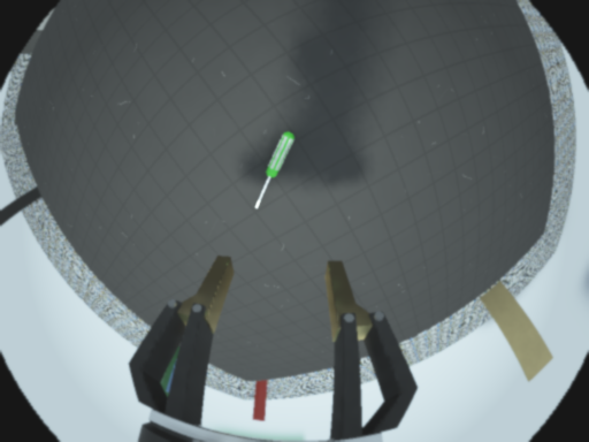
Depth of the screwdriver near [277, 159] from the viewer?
19.8 centimetres
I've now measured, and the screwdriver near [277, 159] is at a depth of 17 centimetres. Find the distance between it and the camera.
17 centimetres
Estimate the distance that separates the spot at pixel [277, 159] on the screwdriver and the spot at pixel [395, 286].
24.4 centimetres
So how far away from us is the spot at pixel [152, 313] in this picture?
31.3 centimetres
